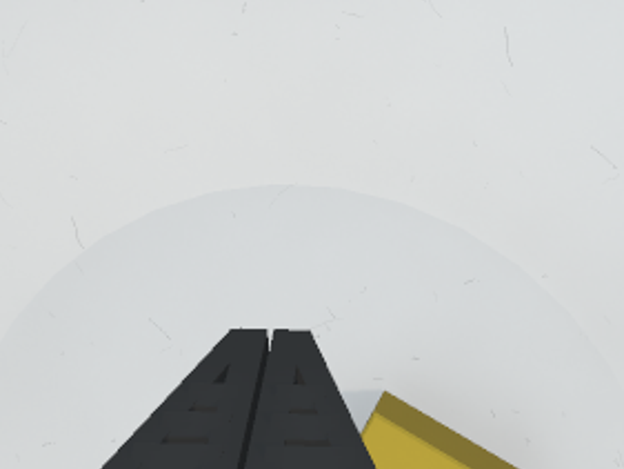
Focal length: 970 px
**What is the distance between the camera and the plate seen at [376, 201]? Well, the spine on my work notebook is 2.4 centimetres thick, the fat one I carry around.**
16 centimetres.

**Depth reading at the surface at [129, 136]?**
16.2 centimetres.

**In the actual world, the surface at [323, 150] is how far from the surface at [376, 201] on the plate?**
1.2 centimetres.

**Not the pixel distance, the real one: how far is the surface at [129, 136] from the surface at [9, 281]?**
3.4 centimetres.

